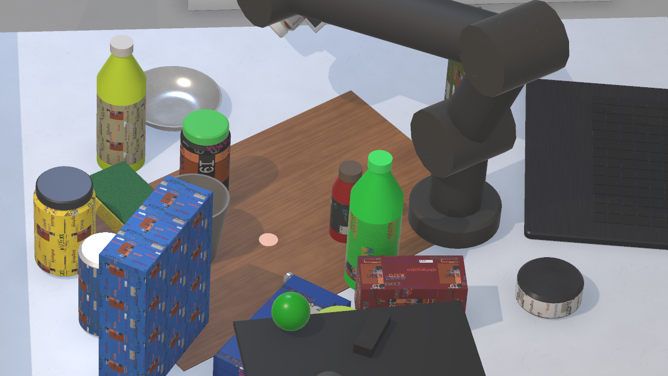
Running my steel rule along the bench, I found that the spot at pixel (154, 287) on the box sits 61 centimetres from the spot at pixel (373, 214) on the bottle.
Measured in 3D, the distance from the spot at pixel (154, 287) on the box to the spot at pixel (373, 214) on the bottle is 61 centimetres.
